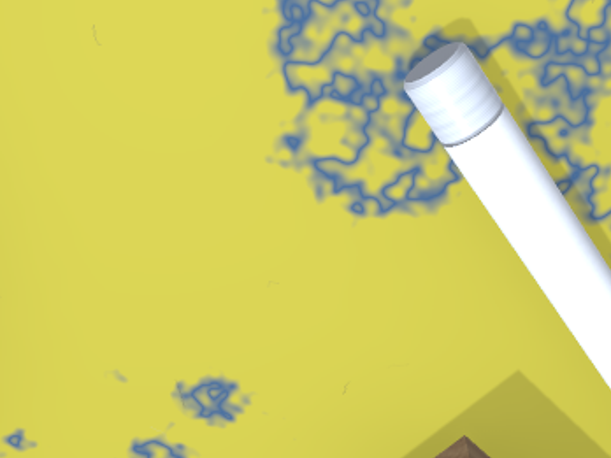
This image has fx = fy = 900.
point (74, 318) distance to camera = 20.8 cm
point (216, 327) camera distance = 20.8 cm
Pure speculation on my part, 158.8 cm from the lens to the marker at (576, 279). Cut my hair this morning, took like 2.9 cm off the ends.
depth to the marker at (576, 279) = 18.4 cm
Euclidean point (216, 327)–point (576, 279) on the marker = 8.1 cm
